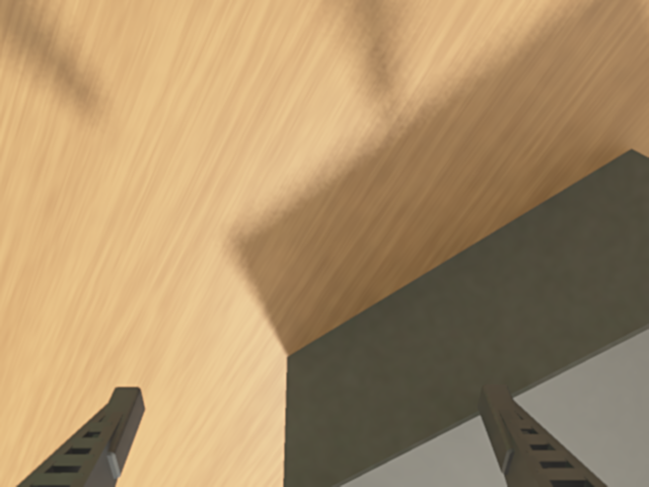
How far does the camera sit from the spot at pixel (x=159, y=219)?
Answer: Seen from the camera, the spot at pixel (x=159, y=219) lies at a depth of 0.186 metres.
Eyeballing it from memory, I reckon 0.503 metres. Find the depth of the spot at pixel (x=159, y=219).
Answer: The spot at pixel (x=159, y=219) is at a depth of 0.186 metres.
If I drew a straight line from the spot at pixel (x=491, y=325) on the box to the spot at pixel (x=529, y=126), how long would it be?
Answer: From the spot at pixel (x=491, y=325) on the box to the spot at pixel (x=529, y=126) it is 0.071 metres.
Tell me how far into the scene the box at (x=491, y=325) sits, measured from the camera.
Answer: The box at (x=491, y=325) sits 0.16 metres from the camera.
